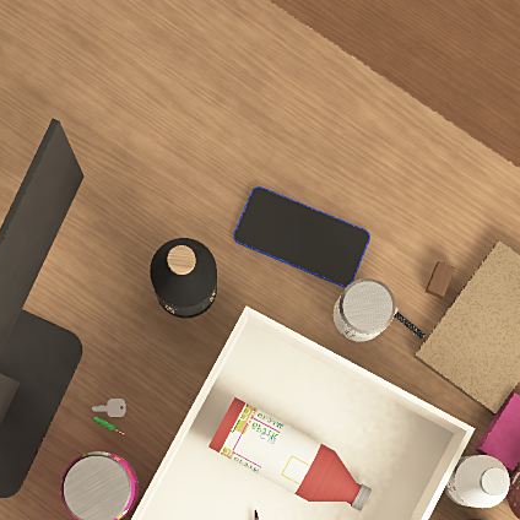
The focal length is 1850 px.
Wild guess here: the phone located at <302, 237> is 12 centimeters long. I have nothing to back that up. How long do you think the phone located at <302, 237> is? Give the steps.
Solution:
Depth ≈ 227.8 cm
Endpoints: (243, 212), (361, 261)
Span in the image = √((361 − 243)² + (261 − 212)²) = 128 px
Actual span = depth × span in the image ÷ focal length = 227.8 × 128 ÷ 1850 = 15.8 cm
